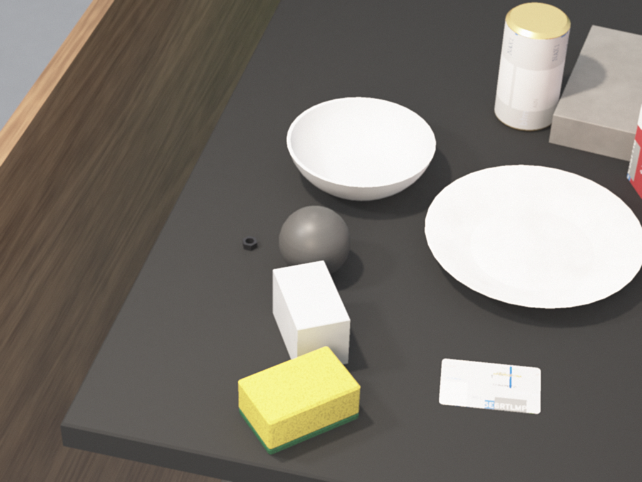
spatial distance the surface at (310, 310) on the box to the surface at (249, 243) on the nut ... 170 mm.
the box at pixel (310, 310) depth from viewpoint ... 1255 mm.
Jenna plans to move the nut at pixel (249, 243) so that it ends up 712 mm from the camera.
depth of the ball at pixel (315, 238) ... 1322 mm.
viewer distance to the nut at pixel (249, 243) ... 1402 mm.
